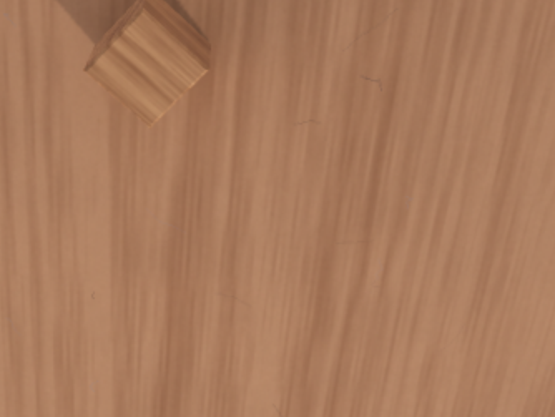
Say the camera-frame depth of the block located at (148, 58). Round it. about 30 cm
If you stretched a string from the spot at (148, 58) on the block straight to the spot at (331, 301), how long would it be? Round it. about 15 cm
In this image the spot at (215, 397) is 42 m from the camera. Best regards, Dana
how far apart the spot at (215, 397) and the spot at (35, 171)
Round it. about 15 cm
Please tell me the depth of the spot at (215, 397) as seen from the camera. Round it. About 42 cm, going by the photo. Is 42 m a typo?
